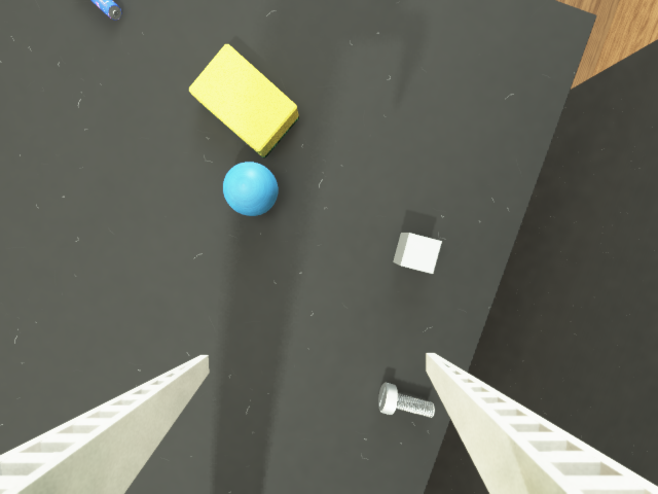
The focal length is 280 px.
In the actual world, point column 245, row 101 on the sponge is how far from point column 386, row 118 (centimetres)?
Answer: ~18.5 cm
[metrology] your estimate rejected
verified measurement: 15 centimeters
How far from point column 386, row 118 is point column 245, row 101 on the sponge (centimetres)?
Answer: 15 cm
